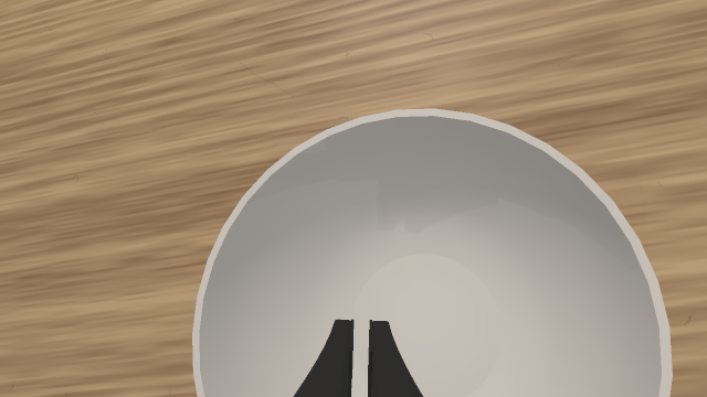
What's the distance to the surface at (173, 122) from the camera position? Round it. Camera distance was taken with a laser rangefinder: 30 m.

About 30 cm, going by the photo. Is 30 m a typo?

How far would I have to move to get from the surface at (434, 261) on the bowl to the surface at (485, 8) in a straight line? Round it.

Roughly 13 cm

